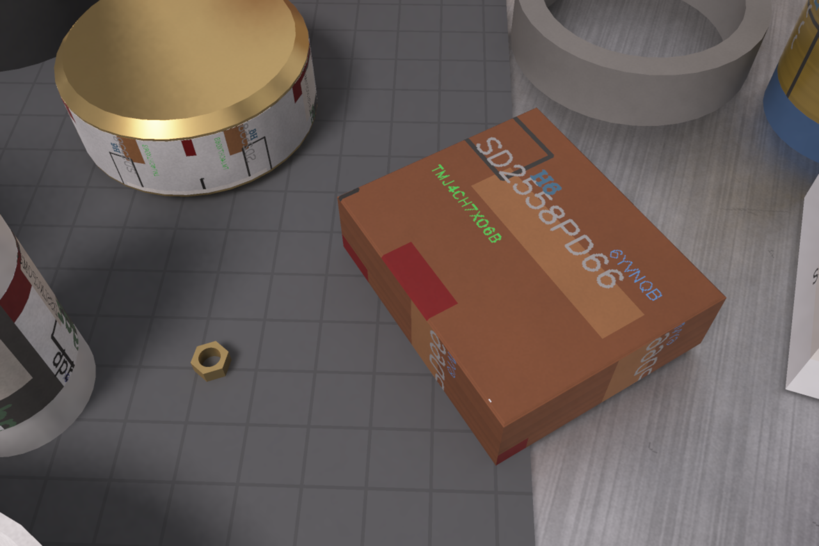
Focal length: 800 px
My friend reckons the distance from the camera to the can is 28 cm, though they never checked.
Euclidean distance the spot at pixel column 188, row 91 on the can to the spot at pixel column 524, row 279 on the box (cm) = 12
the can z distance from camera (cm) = 25
